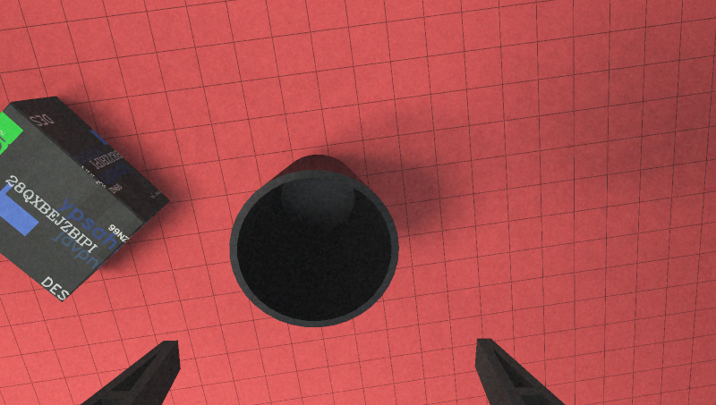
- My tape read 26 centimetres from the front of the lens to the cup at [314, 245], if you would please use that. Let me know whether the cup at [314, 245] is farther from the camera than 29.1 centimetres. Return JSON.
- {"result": false}
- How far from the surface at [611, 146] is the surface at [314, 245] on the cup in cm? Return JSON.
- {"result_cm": 17.8}
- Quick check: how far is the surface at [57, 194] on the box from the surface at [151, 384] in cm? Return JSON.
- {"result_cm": 14.3}
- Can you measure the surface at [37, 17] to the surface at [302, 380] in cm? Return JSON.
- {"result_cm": 24.8}
